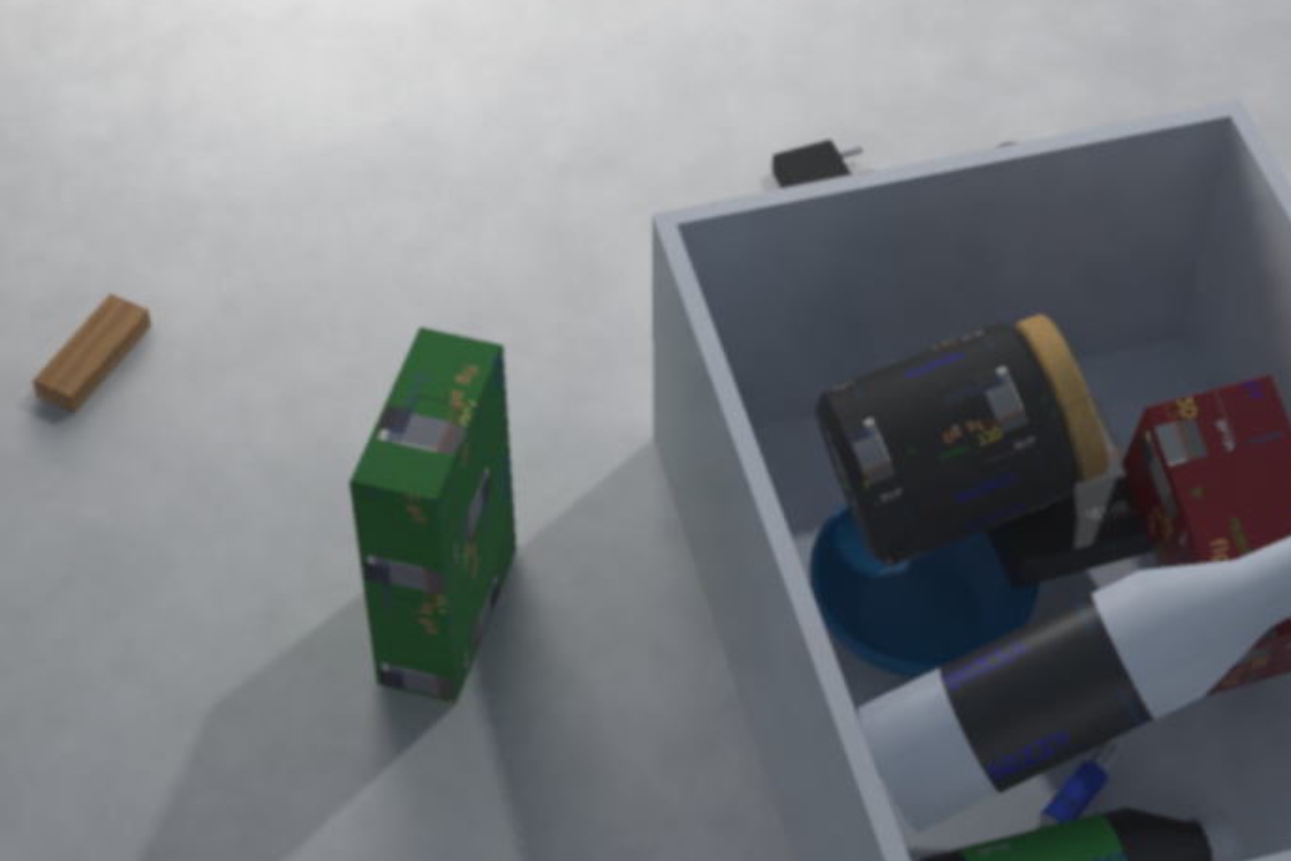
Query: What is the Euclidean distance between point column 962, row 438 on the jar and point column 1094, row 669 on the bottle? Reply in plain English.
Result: Roughly 126 millimeters in a straight line.
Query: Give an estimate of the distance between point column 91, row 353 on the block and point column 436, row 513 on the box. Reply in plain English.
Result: Just about 318 millimeters.
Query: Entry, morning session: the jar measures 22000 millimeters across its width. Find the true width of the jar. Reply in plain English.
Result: About 119 millimeters, going by the photo. Is 22000 millimeters a typo?
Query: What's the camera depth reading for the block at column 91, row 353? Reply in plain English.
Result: Its depth is about 1419 millimeters.
